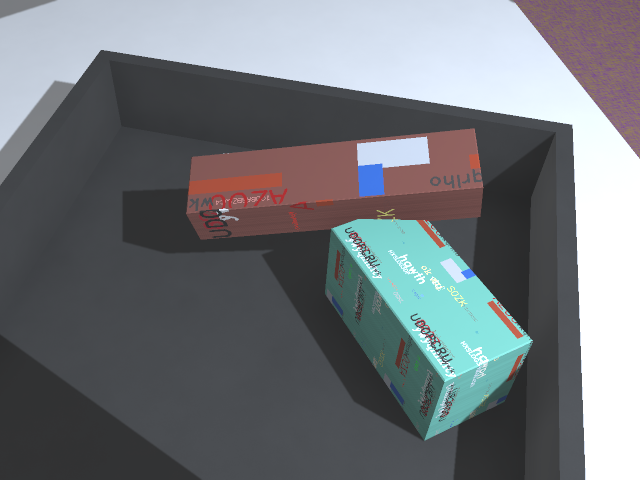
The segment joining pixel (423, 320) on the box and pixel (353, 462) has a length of 10.1 centimetres.
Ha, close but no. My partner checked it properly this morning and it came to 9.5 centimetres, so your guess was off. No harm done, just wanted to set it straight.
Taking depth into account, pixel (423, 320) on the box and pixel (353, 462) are 9.5 centimetres apart.
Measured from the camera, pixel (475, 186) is 44.2 centimetres away.
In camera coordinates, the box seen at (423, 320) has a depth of 41.9 centimetres.
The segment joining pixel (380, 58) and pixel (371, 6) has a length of 9.9 centimetres.
